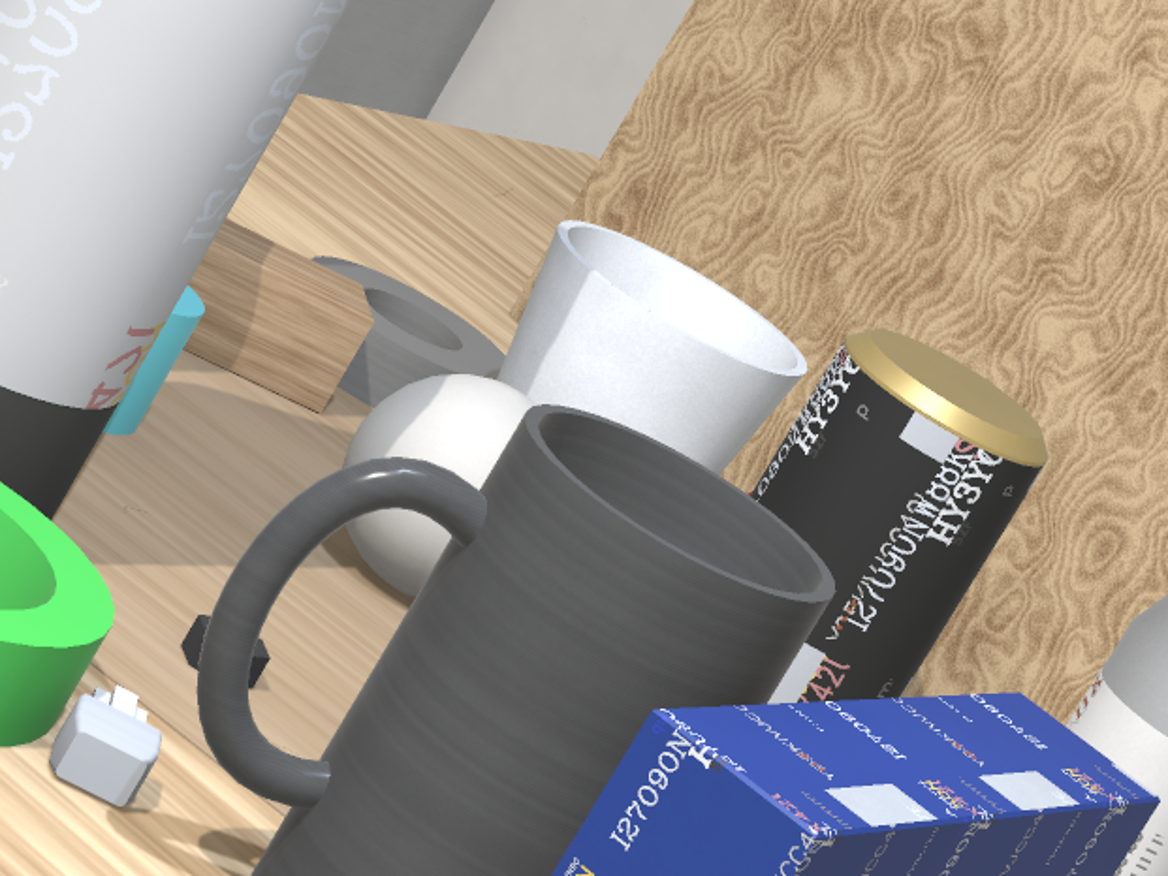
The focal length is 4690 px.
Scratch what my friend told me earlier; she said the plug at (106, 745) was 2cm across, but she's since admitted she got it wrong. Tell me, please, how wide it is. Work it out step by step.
Depth ≈ 92.8 cm
Opposite edges: (66, 720), (153, 763)
Size in pixels = √((153 − 66)² + (763 − 720)²) = 97 px
Real size = depth × size in pixels / focal length = 92.8 × 97 / 4690 = 1.9 cm
